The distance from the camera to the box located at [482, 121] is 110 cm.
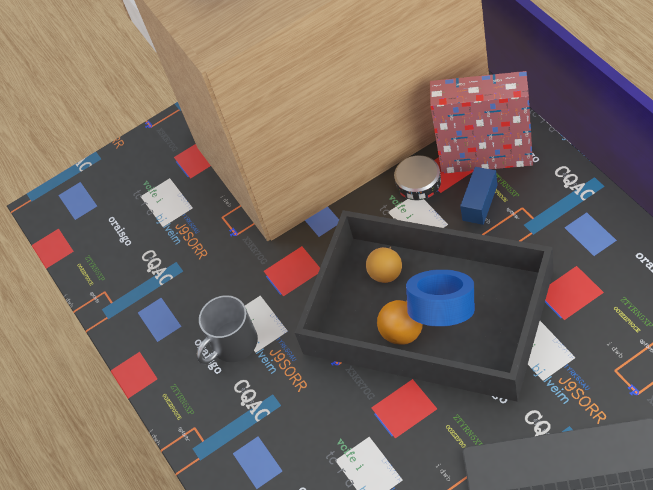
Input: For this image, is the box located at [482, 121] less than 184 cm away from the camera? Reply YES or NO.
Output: YES.
